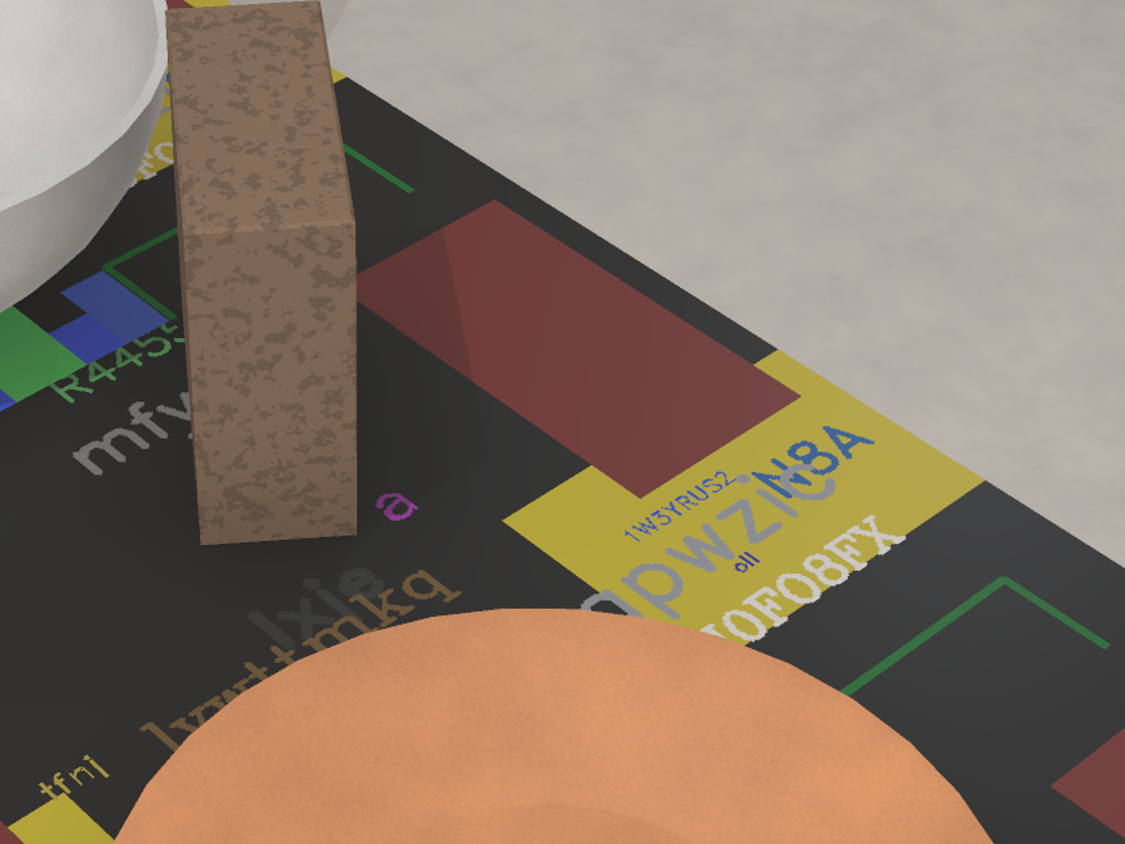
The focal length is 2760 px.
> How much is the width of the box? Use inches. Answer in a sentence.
The width of the box is 1.4 inches.
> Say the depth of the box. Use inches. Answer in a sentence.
The distance from the camera to the box is 22.3 inches.
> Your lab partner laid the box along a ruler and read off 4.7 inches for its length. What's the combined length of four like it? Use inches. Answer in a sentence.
That comes to 18.8 inches.
